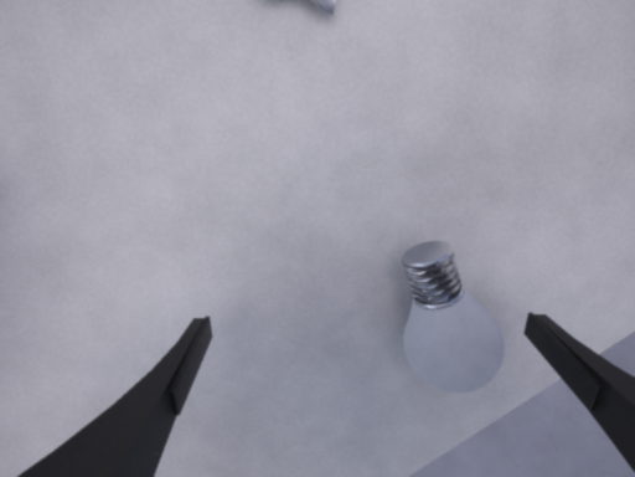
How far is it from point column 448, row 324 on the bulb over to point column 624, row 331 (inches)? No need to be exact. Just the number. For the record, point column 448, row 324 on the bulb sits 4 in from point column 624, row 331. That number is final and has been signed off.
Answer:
4
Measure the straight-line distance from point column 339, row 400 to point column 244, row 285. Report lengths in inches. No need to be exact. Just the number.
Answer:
3
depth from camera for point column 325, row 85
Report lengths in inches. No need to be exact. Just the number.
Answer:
5
